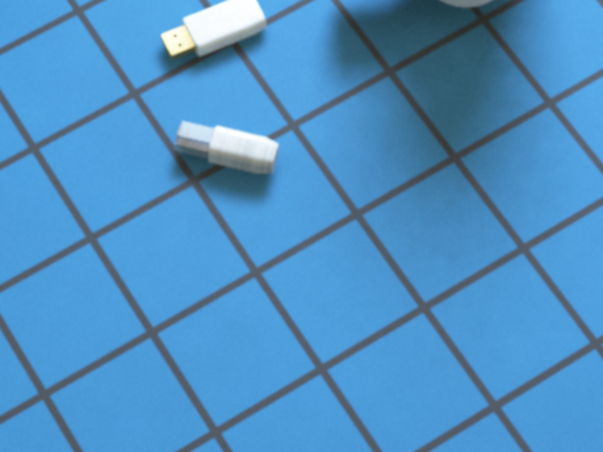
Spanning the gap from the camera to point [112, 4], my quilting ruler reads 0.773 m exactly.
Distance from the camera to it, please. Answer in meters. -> You said it's 0.773 m.
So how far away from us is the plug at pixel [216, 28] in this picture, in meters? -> 0.758 m from the camera.
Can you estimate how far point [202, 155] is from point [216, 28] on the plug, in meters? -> Straight line: 0.062 m.
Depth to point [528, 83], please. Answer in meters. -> It's 0.758 m away.
